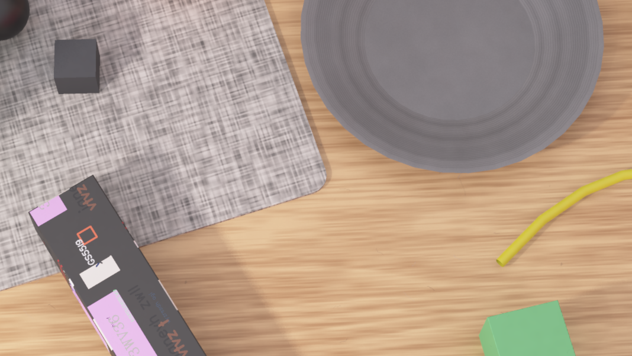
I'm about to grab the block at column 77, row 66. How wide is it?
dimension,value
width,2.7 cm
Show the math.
Real size ≈ 2.7 cm (given)
There's nothing to calculate: the width is 2.7 cm.
